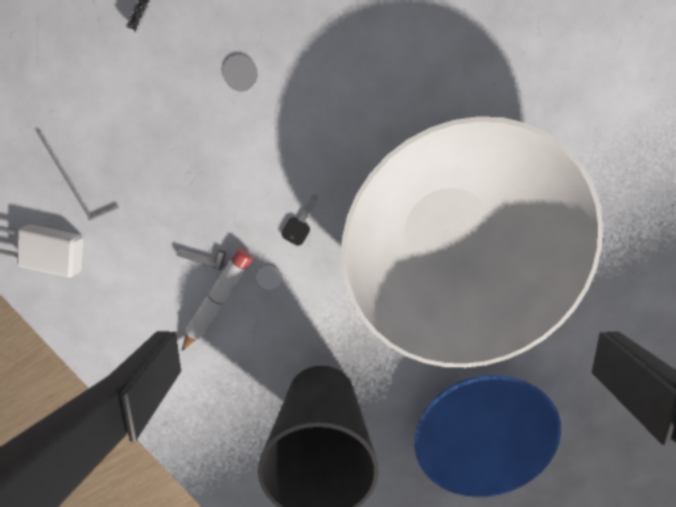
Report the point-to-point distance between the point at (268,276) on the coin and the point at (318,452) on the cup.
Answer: roughly 0.155 m
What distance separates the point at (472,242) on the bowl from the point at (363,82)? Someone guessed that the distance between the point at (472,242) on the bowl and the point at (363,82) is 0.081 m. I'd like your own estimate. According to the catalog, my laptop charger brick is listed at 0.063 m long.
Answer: roughly 0.149 m
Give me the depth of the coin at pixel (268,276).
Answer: roughly 0.342 m
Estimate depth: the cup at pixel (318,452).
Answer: roughly 0.353 m
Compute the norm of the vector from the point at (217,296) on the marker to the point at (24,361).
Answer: roughly 1.325 m
